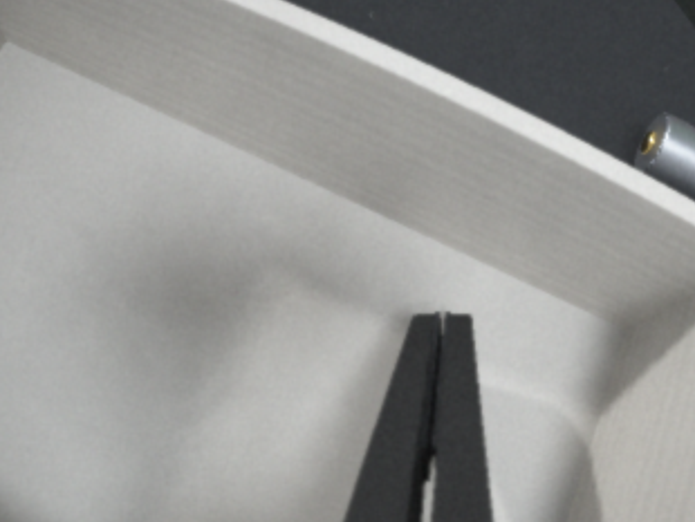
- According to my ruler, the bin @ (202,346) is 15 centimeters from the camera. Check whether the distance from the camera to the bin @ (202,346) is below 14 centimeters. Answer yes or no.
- no
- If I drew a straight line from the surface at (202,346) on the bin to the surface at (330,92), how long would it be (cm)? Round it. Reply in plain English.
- A string stretched from the surface at (202,346) on the bin to the surface at (330,92) would measure 6 centimeters.
